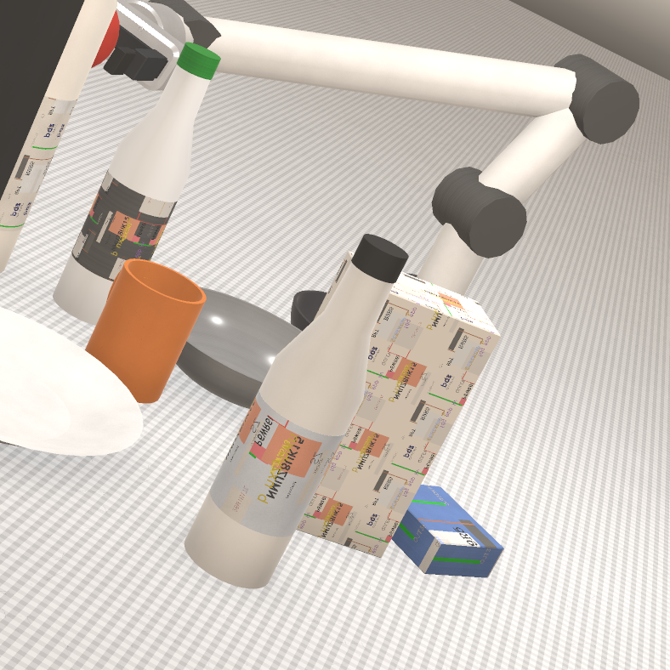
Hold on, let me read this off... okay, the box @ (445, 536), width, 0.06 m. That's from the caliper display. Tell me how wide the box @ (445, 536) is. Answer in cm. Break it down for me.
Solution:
Actual size = 6.0 cm, as given
So the width is 6.0 cm.
